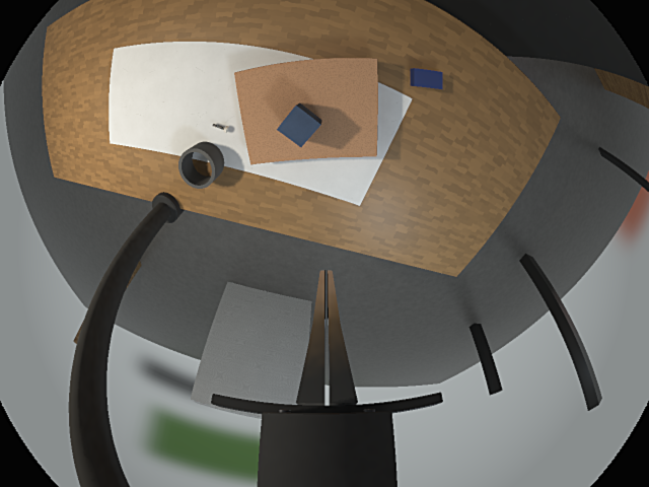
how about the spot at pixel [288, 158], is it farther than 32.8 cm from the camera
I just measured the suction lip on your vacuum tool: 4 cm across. Yep
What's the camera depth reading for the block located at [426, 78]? About 29.4 cm
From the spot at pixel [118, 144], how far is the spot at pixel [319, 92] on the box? About 54 cm
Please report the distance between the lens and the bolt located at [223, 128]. About 37.5 cm
